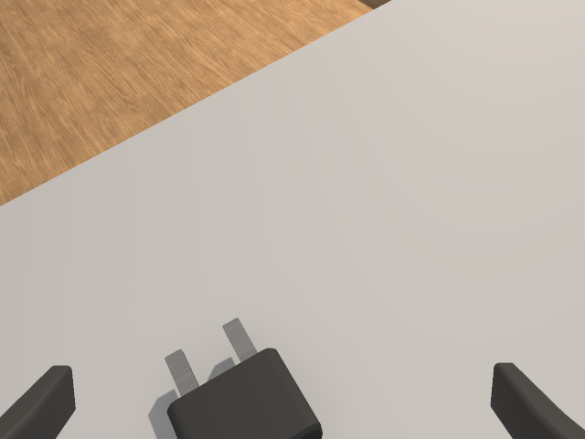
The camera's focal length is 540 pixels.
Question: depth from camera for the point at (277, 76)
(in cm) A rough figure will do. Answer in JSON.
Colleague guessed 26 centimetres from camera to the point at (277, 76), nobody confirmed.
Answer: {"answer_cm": 29}

